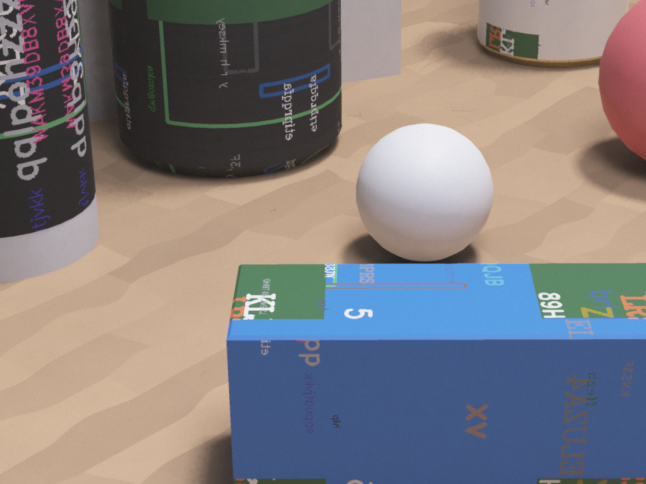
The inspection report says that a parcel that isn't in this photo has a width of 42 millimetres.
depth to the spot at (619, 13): 606 millimetres.
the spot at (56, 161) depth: 430 millimetres.
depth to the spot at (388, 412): 316 millimetres.
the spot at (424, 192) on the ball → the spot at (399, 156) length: 14 millimetres.
